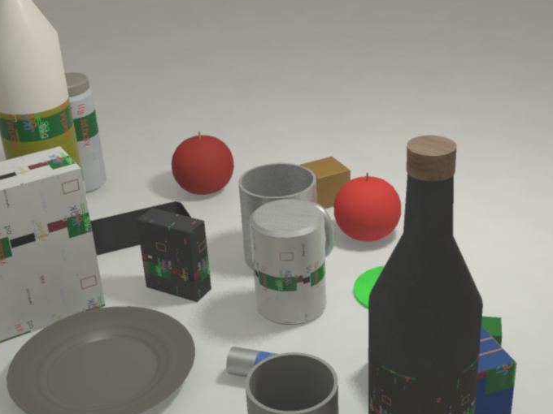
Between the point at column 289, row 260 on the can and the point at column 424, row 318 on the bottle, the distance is 29.6 cm.
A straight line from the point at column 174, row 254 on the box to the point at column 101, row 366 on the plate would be 14.1 cm long.
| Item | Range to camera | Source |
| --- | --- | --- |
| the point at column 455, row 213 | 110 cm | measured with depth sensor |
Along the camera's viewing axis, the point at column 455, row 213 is 110 cm out.
